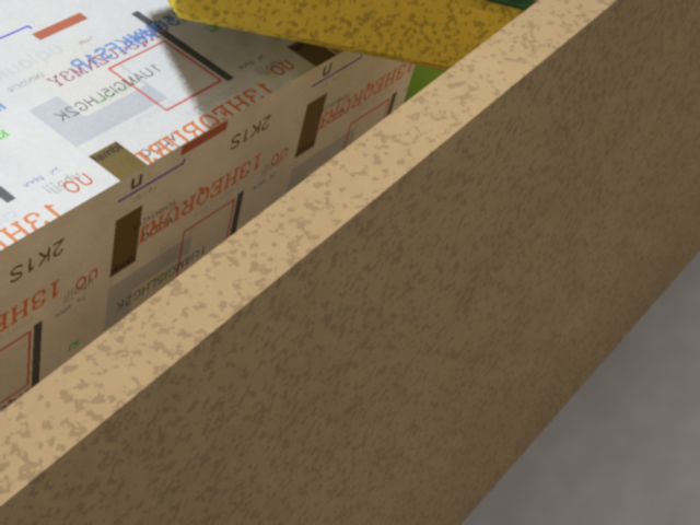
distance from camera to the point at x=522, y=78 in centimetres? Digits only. 20.7
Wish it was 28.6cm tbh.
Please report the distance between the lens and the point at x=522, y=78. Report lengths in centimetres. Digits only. 20.7
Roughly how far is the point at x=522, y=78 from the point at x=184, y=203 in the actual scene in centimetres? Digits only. 9.9
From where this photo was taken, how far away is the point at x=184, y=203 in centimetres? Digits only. 27.7
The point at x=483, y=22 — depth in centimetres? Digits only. 28.6
